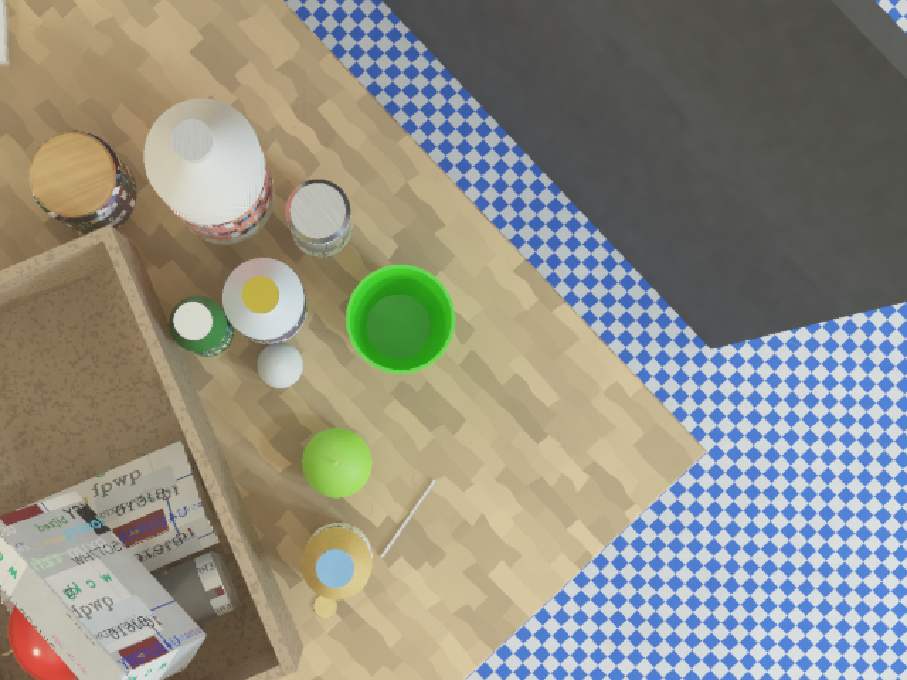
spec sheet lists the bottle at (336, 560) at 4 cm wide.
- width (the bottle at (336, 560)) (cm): 4
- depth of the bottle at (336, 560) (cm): 105
